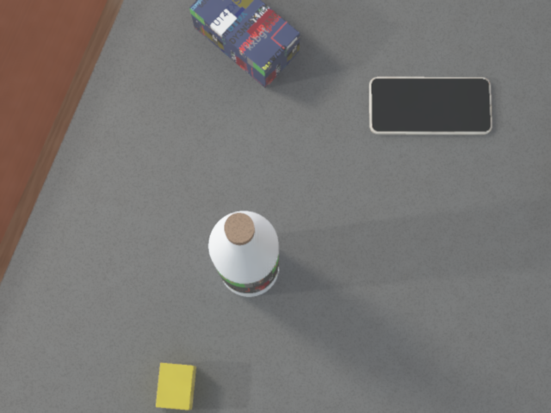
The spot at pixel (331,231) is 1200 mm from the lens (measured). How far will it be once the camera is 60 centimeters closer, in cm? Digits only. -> 60
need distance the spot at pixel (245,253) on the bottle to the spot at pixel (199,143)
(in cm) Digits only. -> 29.4
